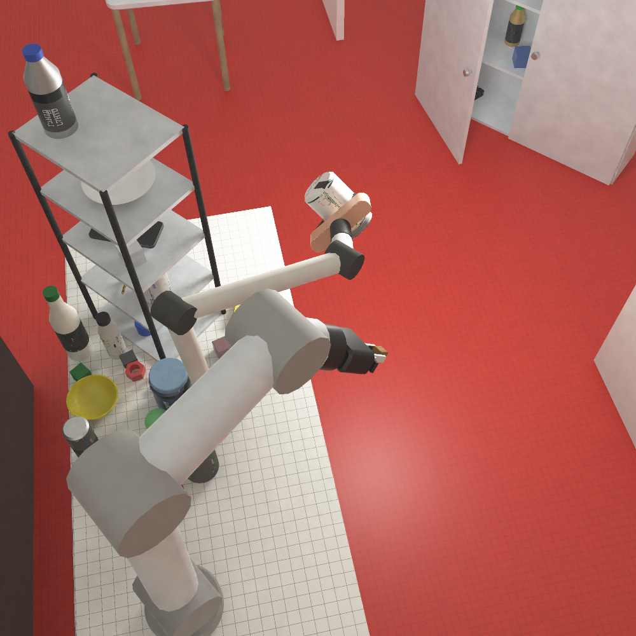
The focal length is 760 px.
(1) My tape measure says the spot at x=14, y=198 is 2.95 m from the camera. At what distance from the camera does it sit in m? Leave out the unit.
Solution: 2.95
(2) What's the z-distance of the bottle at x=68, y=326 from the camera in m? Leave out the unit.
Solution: 1.63
